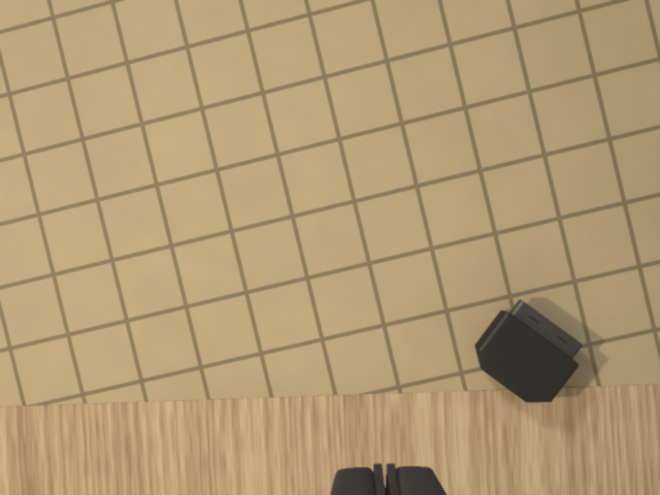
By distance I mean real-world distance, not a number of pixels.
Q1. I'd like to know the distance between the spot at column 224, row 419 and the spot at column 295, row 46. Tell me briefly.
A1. Straight line: 15.8 cm.

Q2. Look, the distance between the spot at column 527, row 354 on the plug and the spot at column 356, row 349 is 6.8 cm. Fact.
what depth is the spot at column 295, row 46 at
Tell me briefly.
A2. 22.7 cm.

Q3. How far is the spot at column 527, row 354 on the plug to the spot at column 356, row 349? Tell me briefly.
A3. Using the given value, 6.8 cm.

